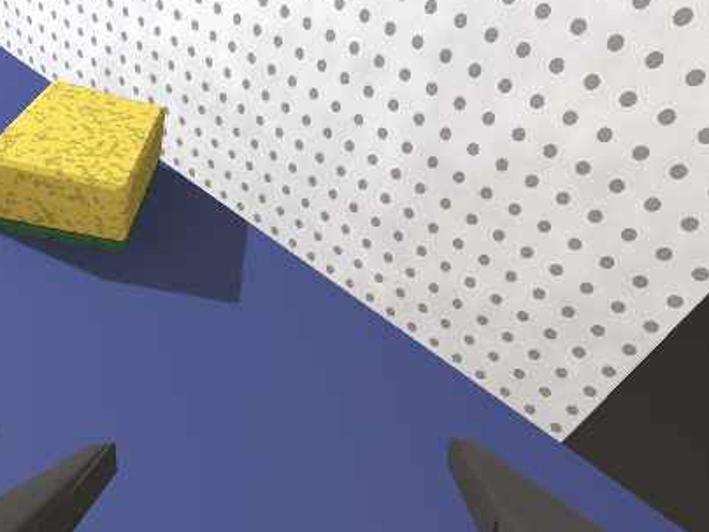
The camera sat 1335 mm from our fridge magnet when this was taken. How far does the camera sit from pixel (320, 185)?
653 mm
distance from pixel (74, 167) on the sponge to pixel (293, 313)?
110 mm
